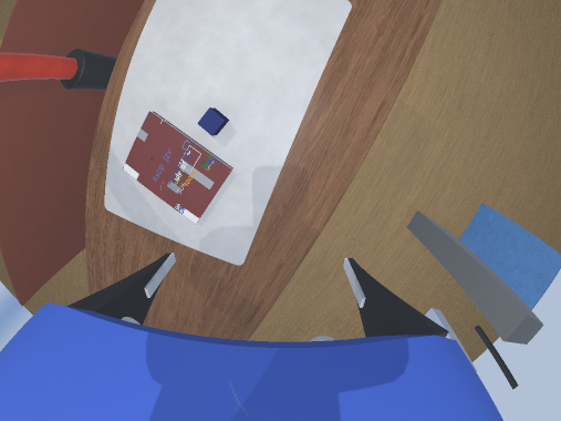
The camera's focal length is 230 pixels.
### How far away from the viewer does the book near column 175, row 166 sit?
~37.3 cm

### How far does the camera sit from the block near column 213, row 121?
~32.9 cm

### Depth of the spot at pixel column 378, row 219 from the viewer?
~144.5 cm

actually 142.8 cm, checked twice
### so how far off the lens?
142.8 cm

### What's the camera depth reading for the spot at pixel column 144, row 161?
~36.4 cm

